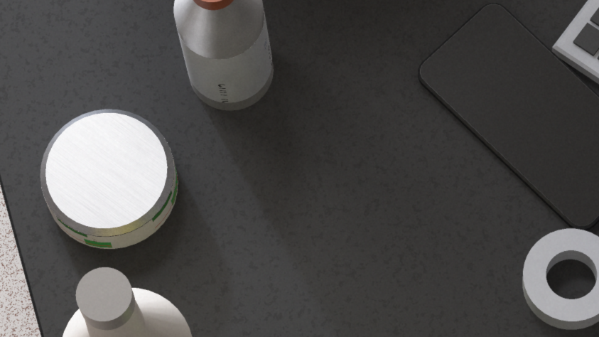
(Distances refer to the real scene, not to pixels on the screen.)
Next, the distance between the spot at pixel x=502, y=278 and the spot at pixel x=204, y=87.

0.22m.

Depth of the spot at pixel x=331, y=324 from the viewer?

1.93m.

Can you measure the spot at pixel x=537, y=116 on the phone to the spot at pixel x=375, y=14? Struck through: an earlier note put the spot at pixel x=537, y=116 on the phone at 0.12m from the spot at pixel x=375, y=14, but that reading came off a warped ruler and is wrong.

0.13m.

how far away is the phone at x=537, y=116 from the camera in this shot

1.96m.

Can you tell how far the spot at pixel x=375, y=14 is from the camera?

2m.

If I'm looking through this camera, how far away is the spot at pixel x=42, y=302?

1.95m.

